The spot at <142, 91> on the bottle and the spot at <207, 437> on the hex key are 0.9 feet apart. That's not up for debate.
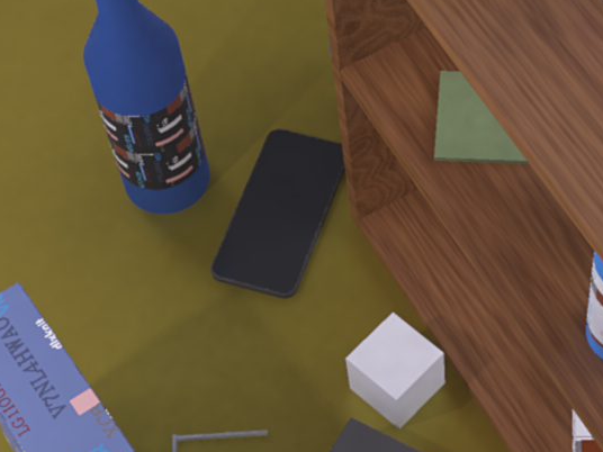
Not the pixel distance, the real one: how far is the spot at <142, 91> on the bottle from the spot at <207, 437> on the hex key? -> 0.9 feet
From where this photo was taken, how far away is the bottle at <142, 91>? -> 4.4 feet
